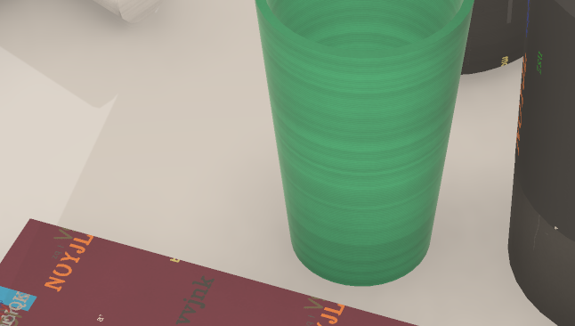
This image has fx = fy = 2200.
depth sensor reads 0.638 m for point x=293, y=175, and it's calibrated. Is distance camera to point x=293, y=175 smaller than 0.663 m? Yes.
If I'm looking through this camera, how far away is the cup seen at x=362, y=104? 0.6 m.
